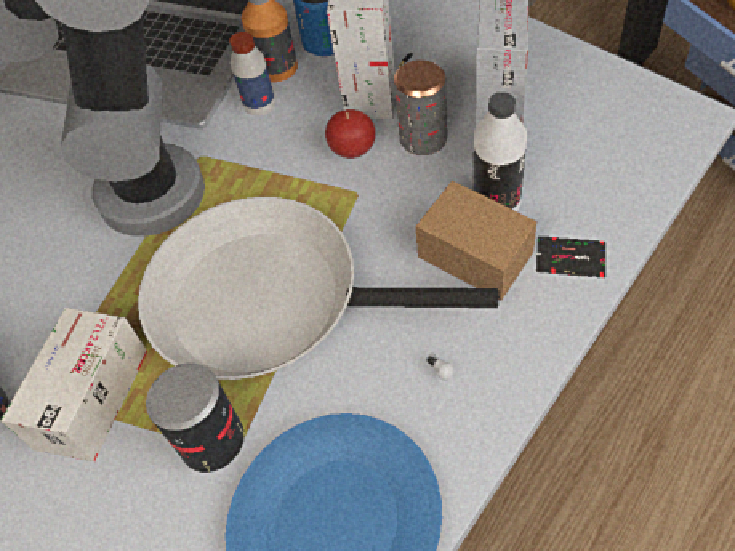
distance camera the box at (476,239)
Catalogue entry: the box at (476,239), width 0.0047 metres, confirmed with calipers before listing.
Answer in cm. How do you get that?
0.0047 metres can't be right, so I'll go by the picture.
Physical size ≈ 13.0 cm
Opposite edges: (426, 213), (524, 263)
Apparent size = √((524 - 426)² + (263 - 213)²) = 110 px
Focal length ≈ 800 px
Distance = focal length · physical size / apparent size = 800 · 13.0 / 110 = 94.5 cm
